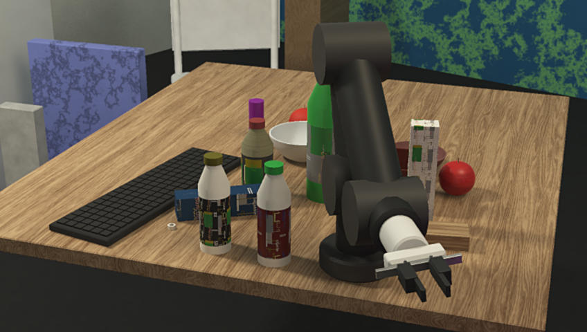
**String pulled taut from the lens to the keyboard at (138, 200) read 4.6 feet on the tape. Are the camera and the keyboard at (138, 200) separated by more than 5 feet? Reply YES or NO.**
NO

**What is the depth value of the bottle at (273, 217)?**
About 3.9 feet

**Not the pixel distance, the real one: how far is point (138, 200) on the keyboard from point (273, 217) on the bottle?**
About 1 foot

